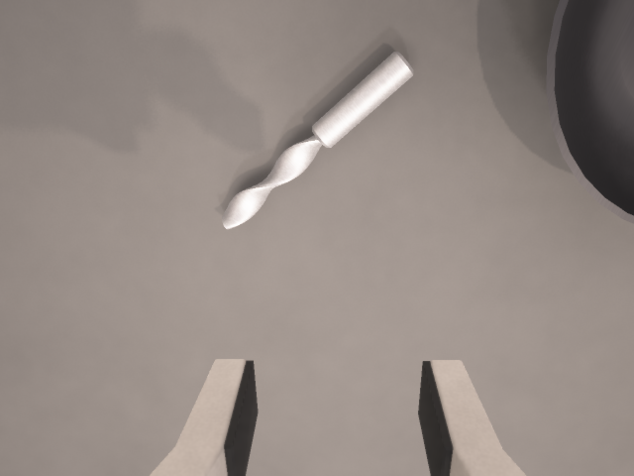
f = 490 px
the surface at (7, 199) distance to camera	24.5 cm
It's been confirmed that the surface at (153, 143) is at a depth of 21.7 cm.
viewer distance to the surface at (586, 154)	19.2 cm
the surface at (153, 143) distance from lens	21.7 cm
